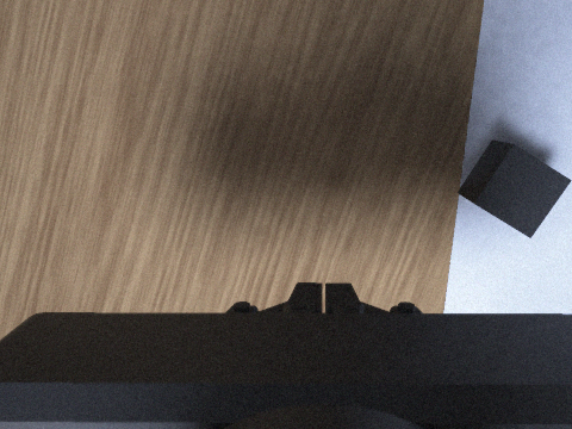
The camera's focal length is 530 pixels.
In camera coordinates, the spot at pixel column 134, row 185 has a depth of 258 mm.
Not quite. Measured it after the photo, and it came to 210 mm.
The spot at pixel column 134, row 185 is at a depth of 210 mm.
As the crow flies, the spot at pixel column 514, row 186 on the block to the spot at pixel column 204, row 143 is 114 mm.
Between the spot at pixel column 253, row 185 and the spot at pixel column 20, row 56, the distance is 98 mm.
